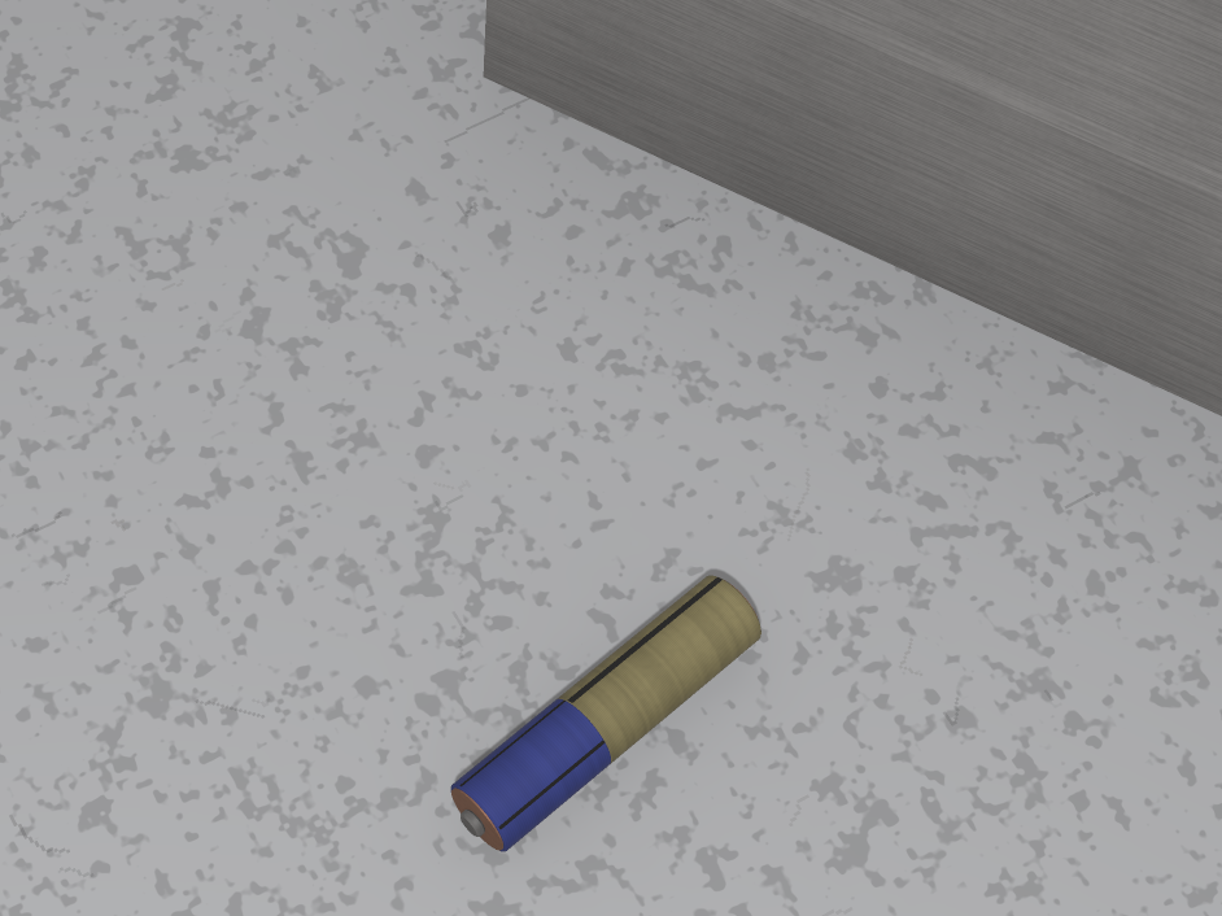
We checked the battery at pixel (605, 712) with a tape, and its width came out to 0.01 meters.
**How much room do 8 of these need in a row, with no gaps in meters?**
That would be 0.08 meters.

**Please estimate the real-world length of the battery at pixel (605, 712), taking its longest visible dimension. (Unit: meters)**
0.045 meters end to end.

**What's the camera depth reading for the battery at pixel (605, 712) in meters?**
0.268 meters.

